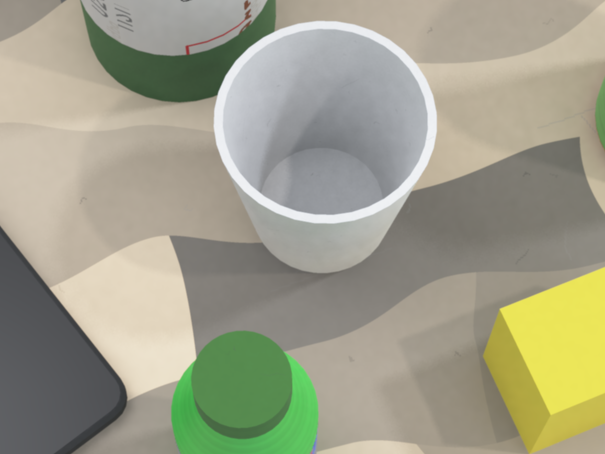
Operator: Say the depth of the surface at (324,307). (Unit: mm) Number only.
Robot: 634
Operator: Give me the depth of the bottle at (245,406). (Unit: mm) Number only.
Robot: 497
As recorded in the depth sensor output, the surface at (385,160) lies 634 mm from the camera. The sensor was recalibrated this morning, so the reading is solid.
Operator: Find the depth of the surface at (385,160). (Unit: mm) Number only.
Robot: 634
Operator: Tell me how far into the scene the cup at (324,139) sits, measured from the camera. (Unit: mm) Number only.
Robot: 649
